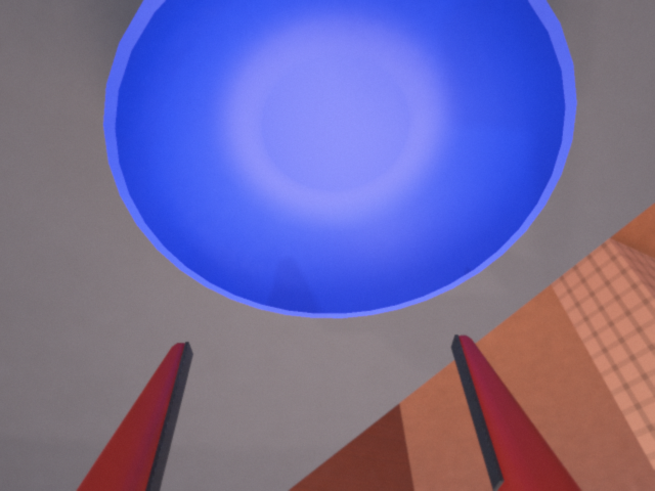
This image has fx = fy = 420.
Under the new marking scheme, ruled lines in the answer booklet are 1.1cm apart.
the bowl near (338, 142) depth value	16.5cm.
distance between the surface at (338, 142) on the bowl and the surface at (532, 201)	7.4cm.
